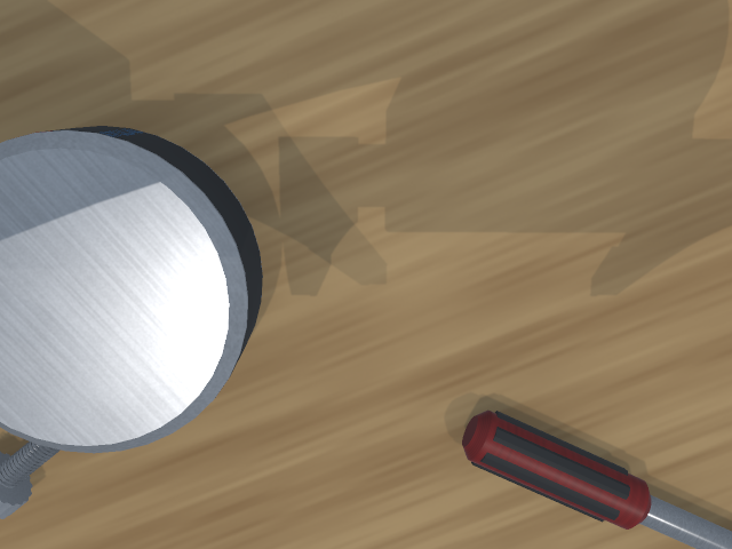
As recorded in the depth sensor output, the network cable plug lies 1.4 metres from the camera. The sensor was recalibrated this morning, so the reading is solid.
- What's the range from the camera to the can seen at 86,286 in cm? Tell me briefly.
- 19.3 cm or so.
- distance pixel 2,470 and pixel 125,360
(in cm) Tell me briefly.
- Looks like 6.7 cm.
